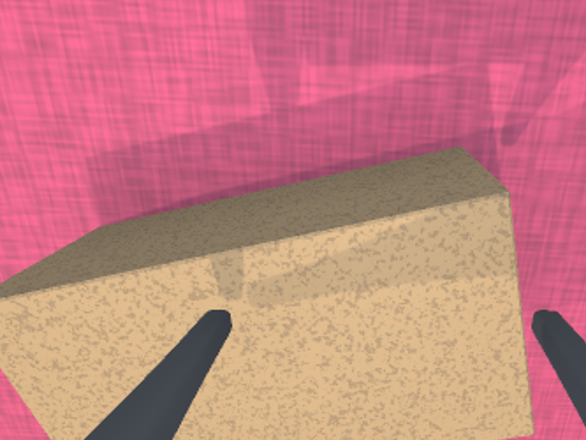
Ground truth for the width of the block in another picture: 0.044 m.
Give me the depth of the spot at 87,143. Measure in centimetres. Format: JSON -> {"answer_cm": 18.9}
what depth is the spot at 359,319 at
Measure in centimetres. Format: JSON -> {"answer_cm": 11.6}
